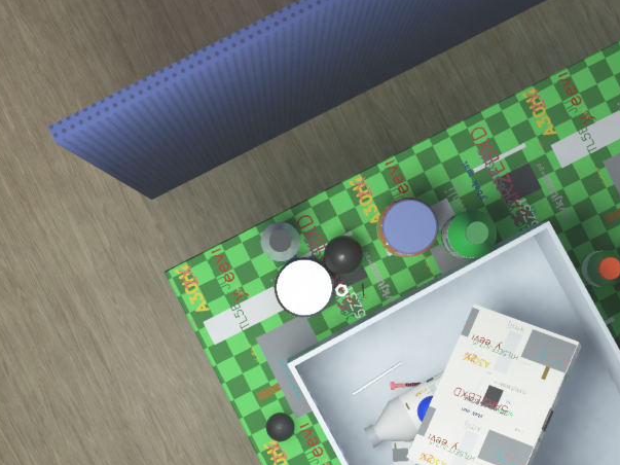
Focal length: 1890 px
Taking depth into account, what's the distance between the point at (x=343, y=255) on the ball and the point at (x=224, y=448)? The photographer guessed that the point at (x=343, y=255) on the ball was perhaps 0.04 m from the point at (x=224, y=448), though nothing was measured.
Straight line: 1.06 m.
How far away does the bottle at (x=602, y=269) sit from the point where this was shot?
Depth: 2.6 m.
